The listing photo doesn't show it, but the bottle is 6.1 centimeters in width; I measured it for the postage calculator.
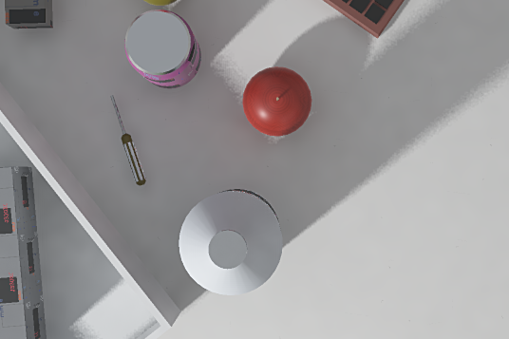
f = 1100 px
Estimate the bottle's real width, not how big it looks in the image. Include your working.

Real span = 6.1 cm (given)
No estimate is needed, so the answer is 6.1 cm.
